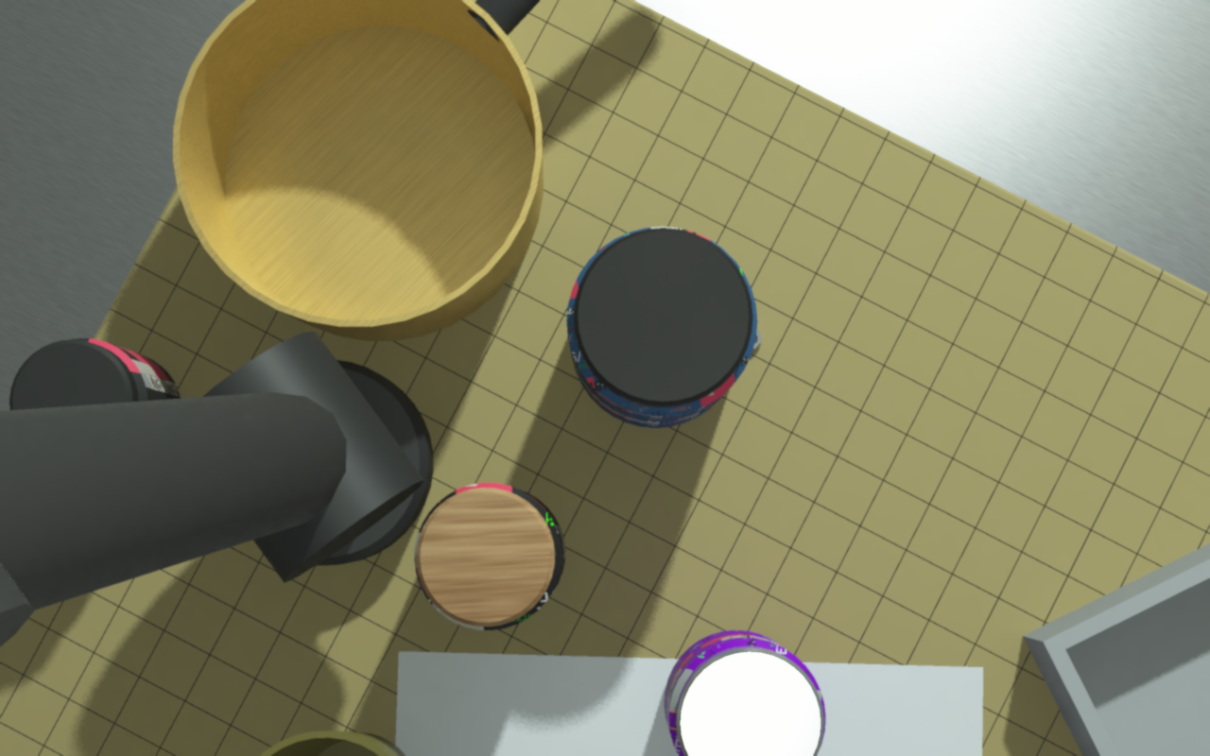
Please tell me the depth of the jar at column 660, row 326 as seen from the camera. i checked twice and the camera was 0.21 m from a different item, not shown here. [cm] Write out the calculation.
Actual span ≈ 9.0 cm
Opposite edges: (589, 395), (729, 255)
Span in the image = √((729 − 589)² + (395 − 255)²) = 198 px
Focal length ≈ 1880 px
Distance = focal length × actual span / span in the image = 1880 × 9.0 / 198 = 85.5 cm
